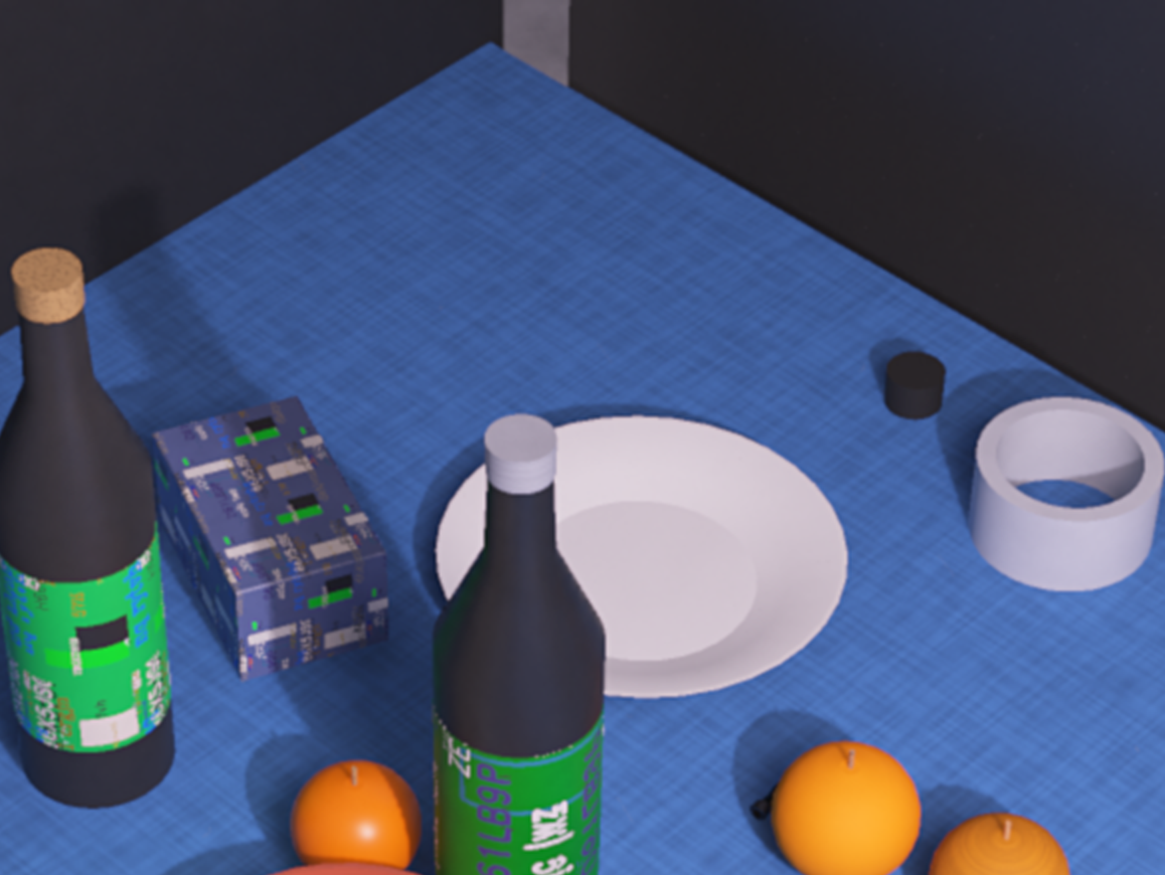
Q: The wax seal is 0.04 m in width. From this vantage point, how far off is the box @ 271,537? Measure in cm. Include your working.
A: Real span ~ 14.1 cm
Edge pixels: (214, 418), (332, 655)
Apparent span = sqrt((332 - 214)**2 + (655 - 418)**2) = 265 px
Focal length ~ 3770 px
Depth = focal length * real span / apparent span = 3770 * 14.1 / 265 = 200.6 cm
